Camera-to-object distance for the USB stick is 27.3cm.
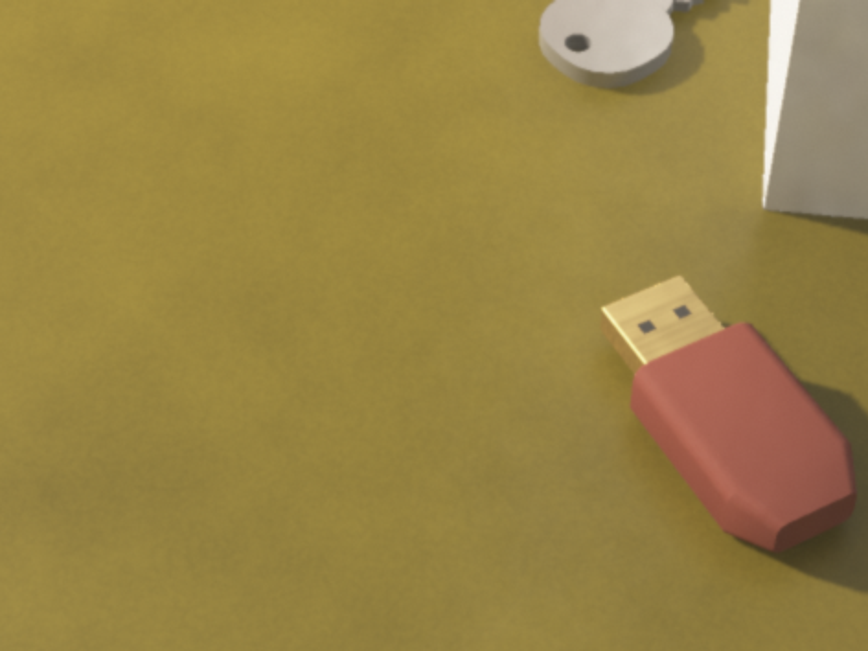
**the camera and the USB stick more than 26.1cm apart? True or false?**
True

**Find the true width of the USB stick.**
2.1cm

